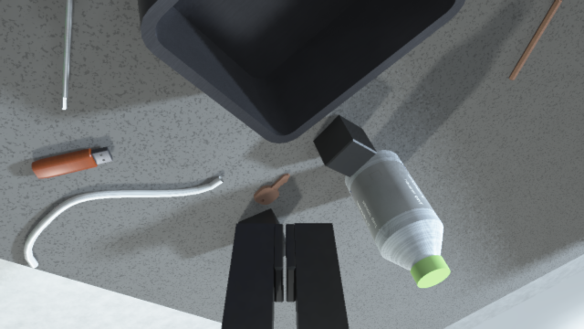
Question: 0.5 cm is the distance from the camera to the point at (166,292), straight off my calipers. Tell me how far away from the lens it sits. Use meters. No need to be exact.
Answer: It looks closer to 0.5 meters, so I'd double-check that 0.5 cm.

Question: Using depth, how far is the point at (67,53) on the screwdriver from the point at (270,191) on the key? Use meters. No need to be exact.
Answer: Somewhere around 0.22 meters.

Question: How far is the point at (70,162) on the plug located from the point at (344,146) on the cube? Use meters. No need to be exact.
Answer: The distance is about 0.21 meters.

